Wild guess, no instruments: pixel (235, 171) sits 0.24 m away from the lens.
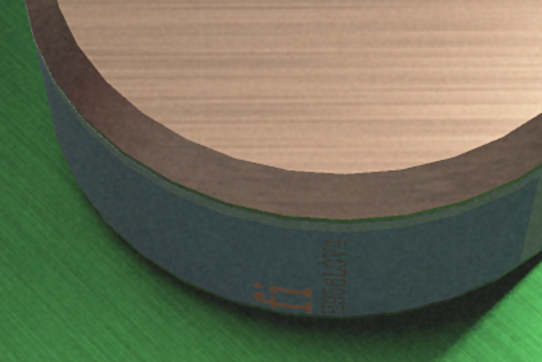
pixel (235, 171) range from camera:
0.2 m
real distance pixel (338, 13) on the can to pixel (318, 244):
0.03 m
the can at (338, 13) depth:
0.21 m
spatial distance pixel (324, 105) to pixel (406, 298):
0.03 m
